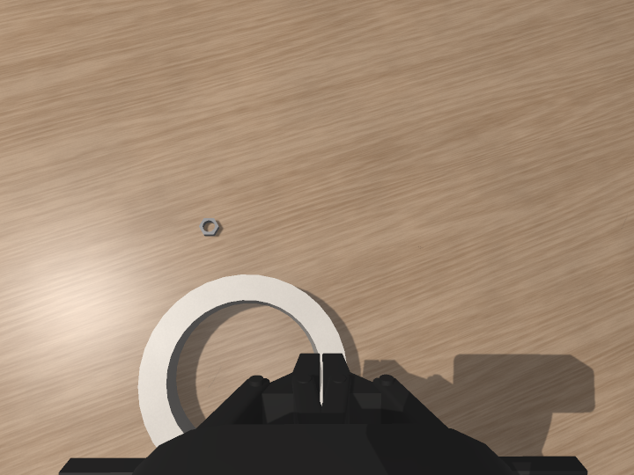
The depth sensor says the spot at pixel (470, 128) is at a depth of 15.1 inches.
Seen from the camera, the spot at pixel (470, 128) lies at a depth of 15.1 inches.
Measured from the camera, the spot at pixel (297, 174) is 14.1 inches away.
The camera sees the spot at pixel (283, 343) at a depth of 13 inches.
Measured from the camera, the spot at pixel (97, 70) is 14.2 inches away.
